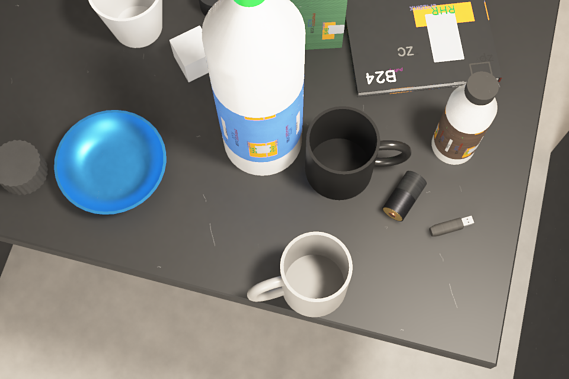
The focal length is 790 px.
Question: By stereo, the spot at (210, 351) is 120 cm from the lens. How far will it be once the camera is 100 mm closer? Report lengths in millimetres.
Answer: 1100 mm

